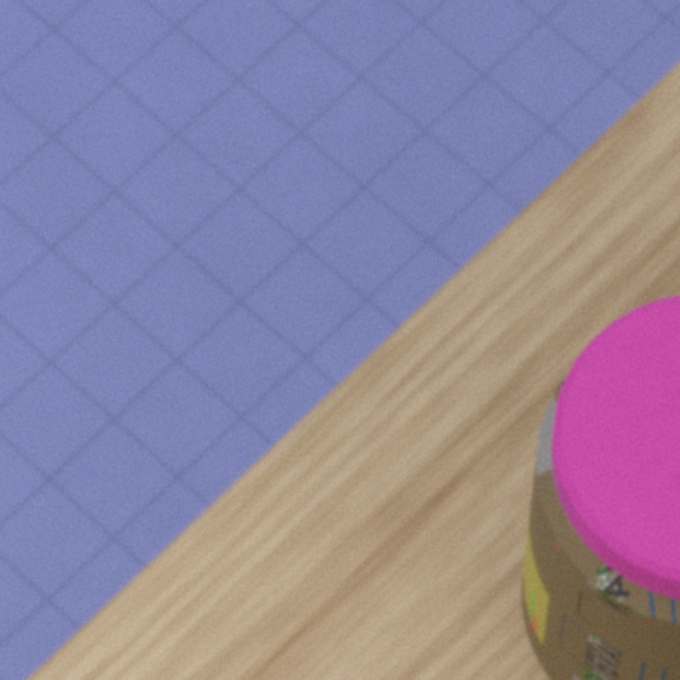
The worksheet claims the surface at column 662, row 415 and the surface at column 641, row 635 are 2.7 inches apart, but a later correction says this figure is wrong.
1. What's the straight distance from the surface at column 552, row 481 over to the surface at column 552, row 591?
1.5 inches.
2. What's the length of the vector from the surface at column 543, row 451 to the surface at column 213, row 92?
39 inches.
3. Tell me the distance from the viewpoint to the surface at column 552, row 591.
41 inches.
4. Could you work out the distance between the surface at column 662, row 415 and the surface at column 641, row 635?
2.2 inches.
